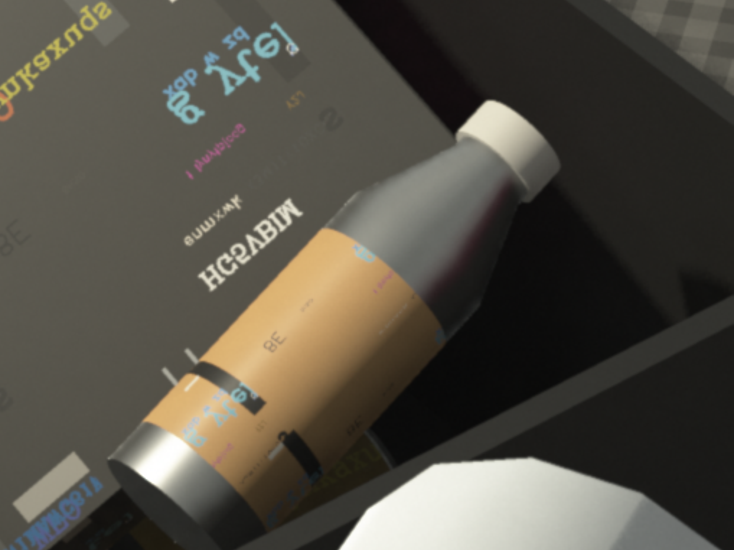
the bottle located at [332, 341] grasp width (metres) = 0.05
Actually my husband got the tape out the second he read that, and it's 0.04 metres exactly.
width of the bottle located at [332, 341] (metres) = 0.04
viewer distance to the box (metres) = 1.17
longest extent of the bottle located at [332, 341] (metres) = 0.13
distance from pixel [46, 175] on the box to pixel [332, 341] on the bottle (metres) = 0.1
